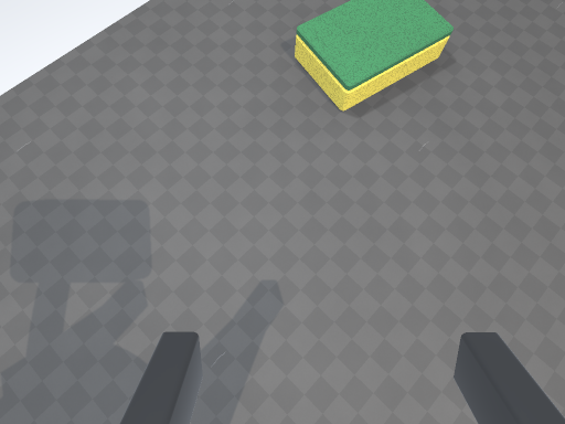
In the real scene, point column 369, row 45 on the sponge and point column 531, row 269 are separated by 7 in, point to point.
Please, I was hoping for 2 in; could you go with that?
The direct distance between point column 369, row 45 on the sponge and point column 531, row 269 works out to 7 in.
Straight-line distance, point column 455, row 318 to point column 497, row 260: 2 in.
